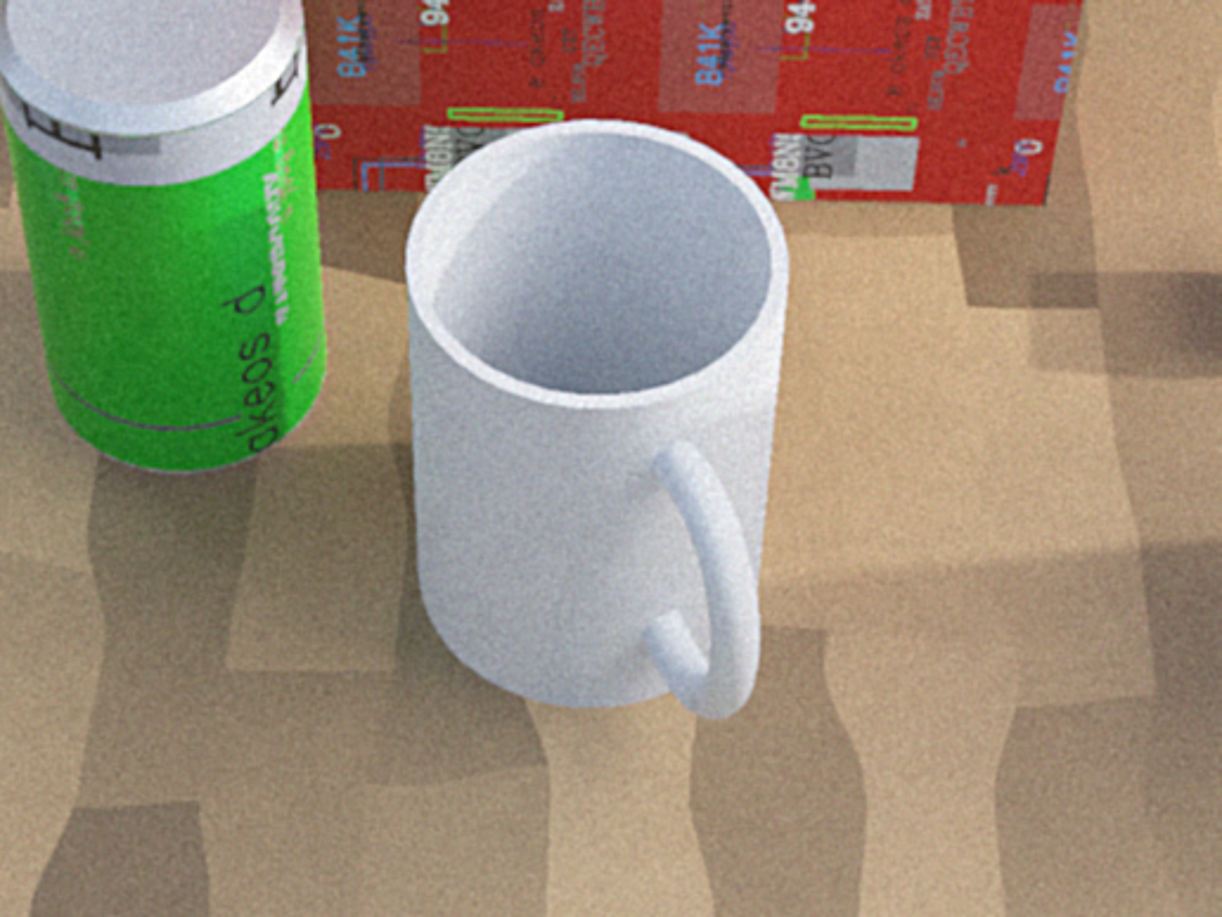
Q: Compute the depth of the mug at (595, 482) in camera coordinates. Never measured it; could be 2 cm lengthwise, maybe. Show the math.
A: Real size ≈ 13.0 cm
Opposite edges: (563, 705), (608, 122)
Size in the image = √((608 - 563)² + (705 - 122)²) = 585 px
Focal length ≈ 3400 px
Distance from the camera = focal length · real size / size in the image = 3400 · 13.0 / 585 = 75.6 cm
